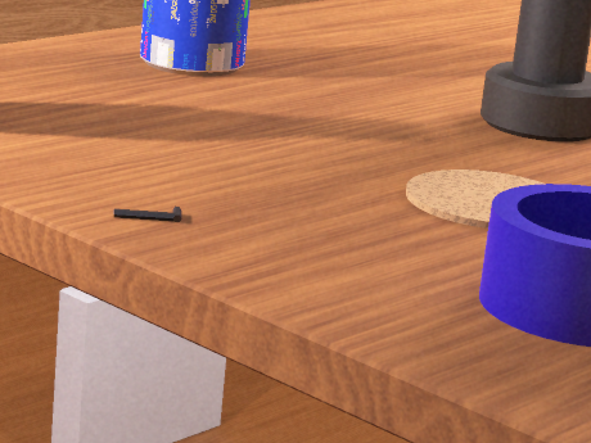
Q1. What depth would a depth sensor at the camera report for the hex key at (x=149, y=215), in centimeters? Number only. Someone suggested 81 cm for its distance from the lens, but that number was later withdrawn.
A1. 96

